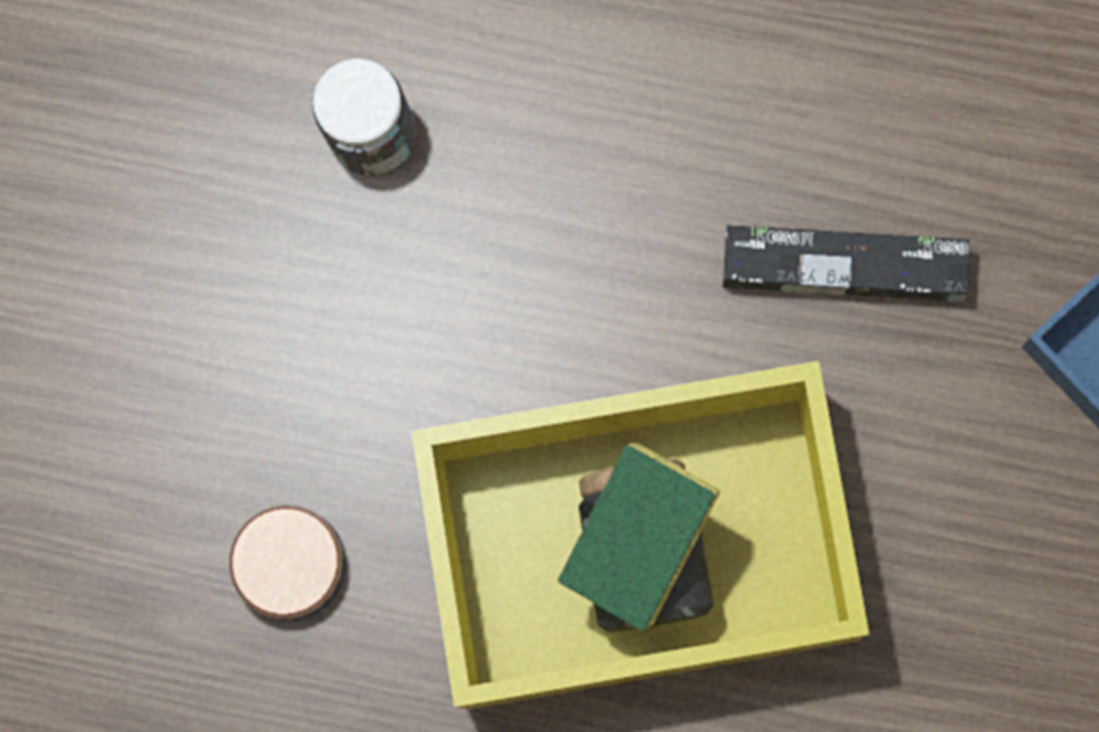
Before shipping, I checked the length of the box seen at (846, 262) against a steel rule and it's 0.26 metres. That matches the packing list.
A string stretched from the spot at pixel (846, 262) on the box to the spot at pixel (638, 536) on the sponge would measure 0.39 metres.
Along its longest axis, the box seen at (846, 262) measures 0.26 metres.
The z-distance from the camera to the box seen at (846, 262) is 2.97 metres.
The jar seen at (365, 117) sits 2.89 metres from the camera.
